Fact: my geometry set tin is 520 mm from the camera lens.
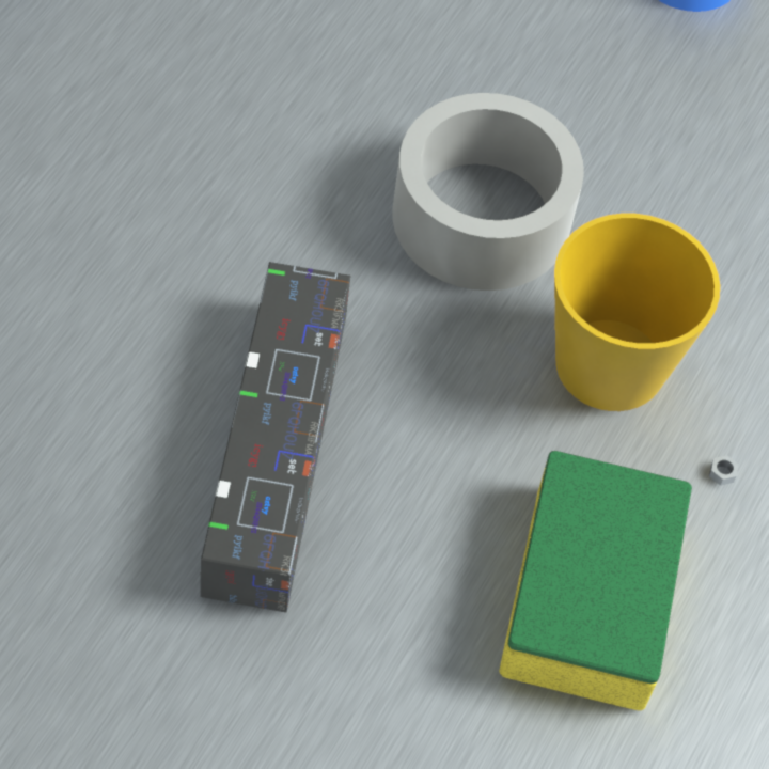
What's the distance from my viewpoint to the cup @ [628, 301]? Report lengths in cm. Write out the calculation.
Actual size ≈ 7.8 cm
Opposite edges: (554, 312), (713, 312)
Apparent size = 713 − 554 = 159 px
Focal length ≈ 2050 px
Depth = focal length × actual size ÷ apparent size = 2050 × 7.8 ÷ 159 = 100.6 cm
